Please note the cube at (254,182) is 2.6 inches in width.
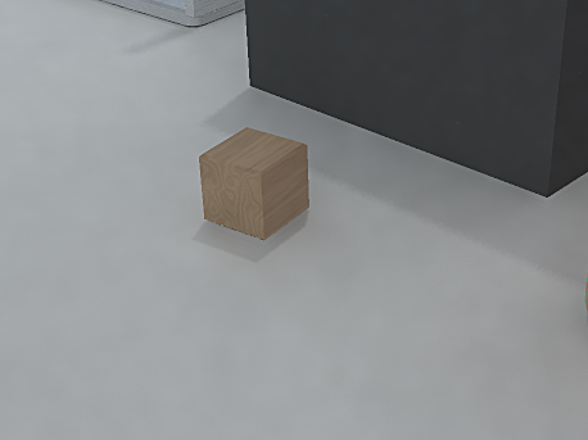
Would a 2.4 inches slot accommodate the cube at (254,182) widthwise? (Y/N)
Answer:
N
